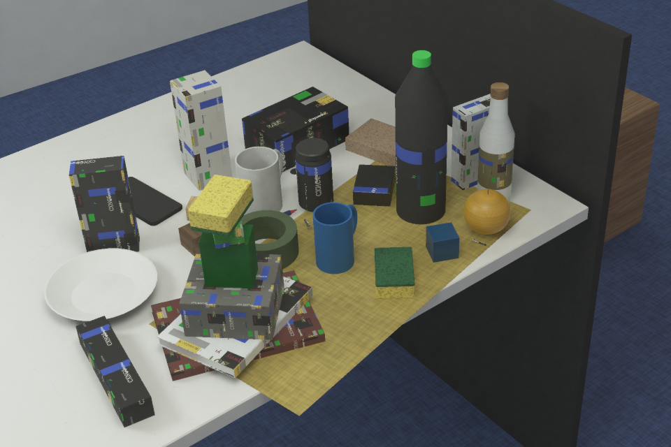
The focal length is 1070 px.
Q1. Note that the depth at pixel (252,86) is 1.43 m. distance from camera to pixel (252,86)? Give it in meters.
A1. 1.43 m

